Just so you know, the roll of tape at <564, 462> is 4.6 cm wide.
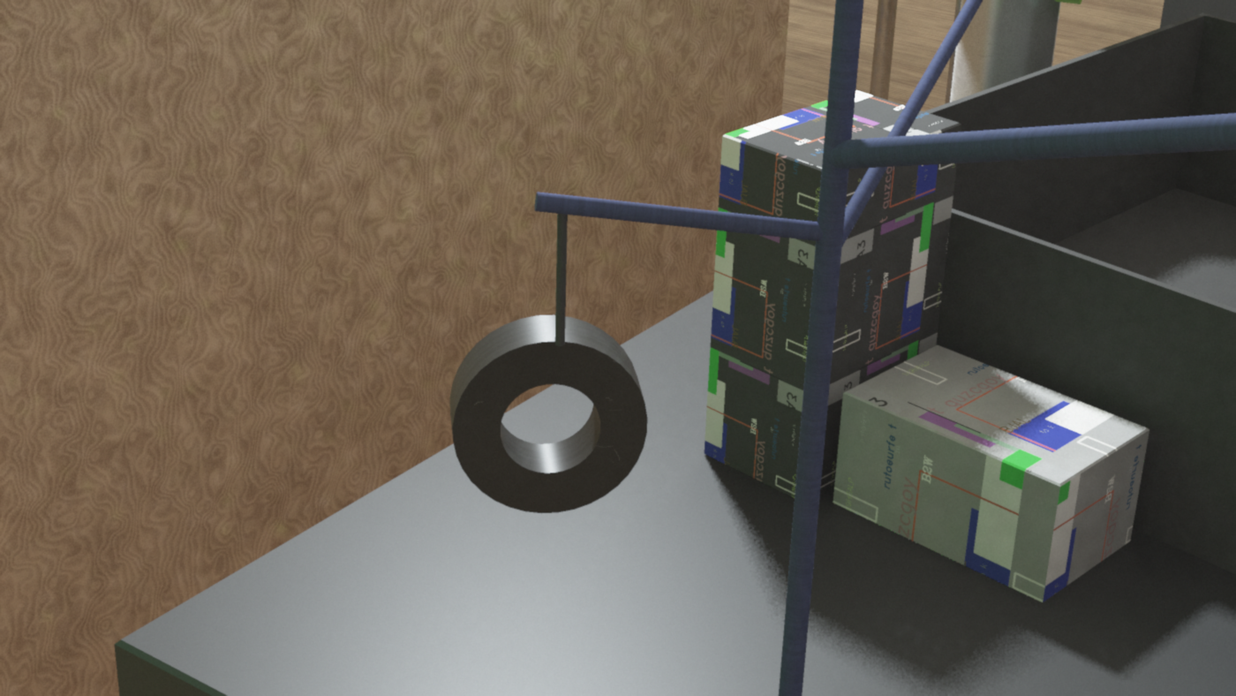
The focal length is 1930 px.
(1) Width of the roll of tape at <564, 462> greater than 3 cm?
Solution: Yes.
